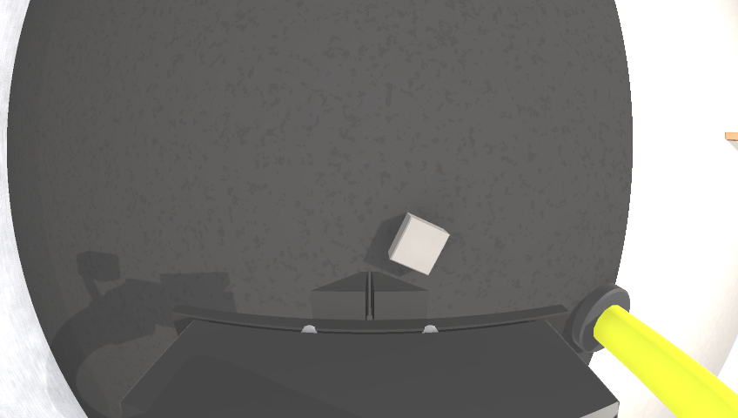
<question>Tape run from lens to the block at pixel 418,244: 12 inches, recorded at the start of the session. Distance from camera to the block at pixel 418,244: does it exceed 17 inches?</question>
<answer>no</answer>
